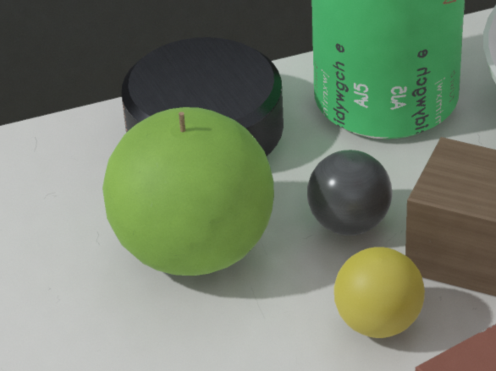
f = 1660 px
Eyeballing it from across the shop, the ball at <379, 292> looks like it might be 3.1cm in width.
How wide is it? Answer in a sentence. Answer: I'd put it at 4.2cm.
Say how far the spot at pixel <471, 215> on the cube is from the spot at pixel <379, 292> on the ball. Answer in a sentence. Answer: My estimate is 5.9cm.
